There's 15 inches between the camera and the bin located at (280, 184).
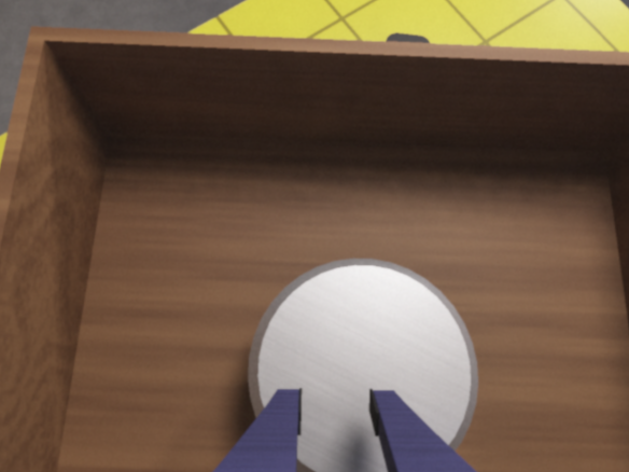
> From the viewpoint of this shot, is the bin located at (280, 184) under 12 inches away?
Nope.
